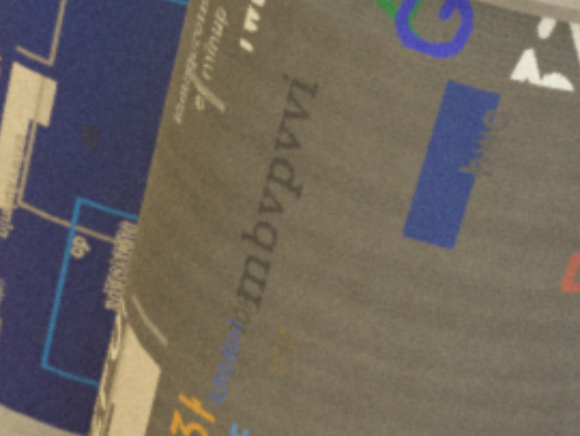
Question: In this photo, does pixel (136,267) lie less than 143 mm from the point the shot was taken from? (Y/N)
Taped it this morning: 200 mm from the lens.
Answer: N

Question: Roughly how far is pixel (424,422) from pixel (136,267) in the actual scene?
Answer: around 34 mm

